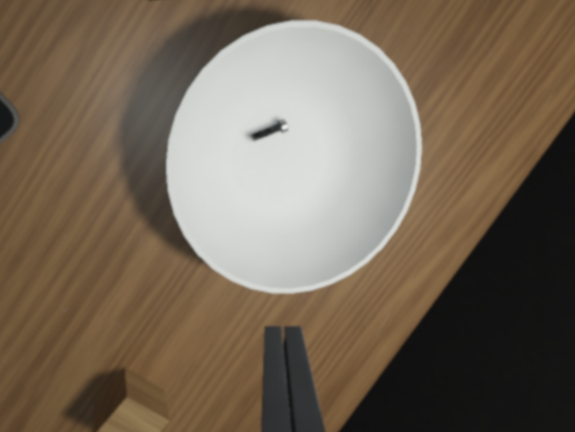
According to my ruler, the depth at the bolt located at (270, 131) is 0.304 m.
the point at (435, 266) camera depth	0.393 m
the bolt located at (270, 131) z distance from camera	0.304 m
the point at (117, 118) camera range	0.28 m
